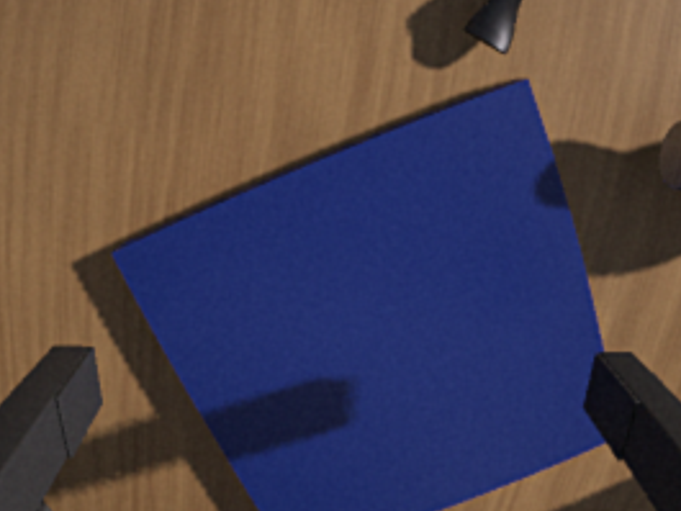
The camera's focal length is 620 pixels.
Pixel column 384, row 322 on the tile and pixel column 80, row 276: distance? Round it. 8 cm
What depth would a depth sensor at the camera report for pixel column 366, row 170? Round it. 14 cm
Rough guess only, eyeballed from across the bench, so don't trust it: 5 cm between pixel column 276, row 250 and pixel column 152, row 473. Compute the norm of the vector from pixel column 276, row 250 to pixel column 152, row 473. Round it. 8 cm
